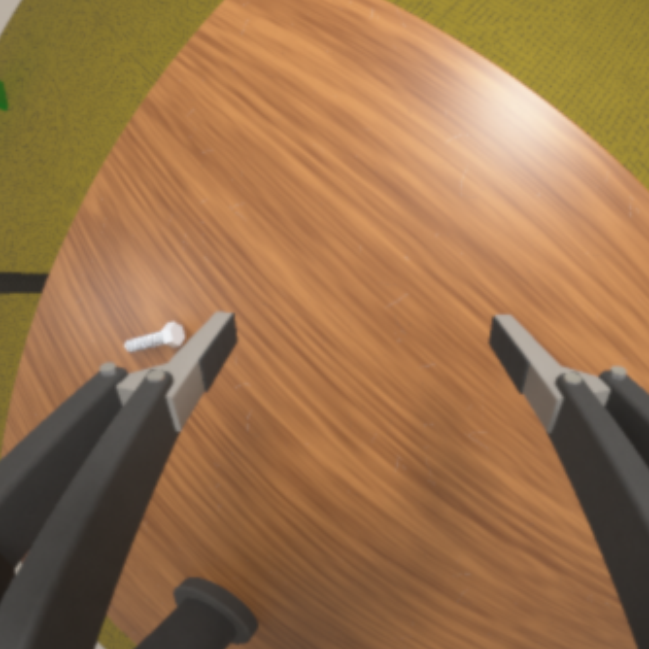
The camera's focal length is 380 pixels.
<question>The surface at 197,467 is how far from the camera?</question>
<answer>roughly 283 millimetres</answer>
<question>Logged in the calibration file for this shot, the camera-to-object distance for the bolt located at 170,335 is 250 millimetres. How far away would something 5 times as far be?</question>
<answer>1250 millimetres</answer>
